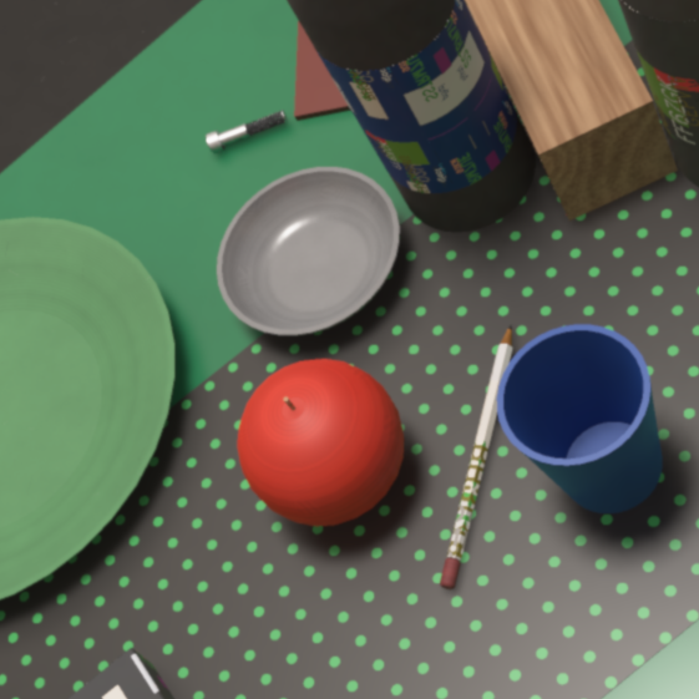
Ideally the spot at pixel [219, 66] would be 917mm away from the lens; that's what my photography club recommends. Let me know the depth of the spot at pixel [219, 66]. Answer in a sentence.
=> Along the camera's viewing axis, the spot at pixel [219, 66] is 1137mm out.
